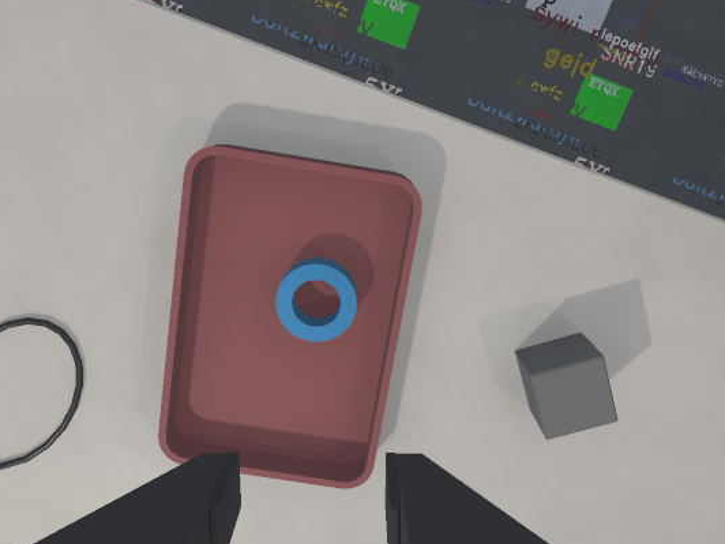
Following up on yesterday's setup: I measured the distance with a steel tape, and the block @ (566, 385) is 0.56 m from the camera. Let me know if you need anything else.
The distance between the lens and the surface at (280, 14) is 1.481 m.
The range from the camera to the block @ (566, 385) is 0.56 m.
